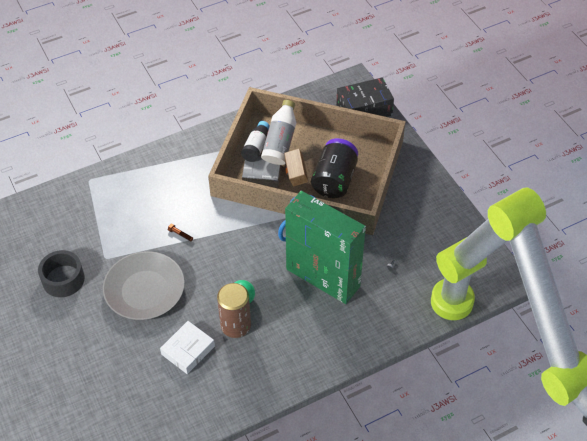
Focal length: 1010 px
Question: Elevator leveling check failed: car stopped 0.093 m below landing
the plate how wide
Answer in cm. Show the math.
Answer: Depth ≈ 222.1 cm
Edges: (105, 298), (182, 272)
Size in the image = √((182 - 105)² + (298 - 272)²) = 81 px
Real size = depth × size in the image / focal length = 222.1 × 81 / 1010 = 17.8 cm
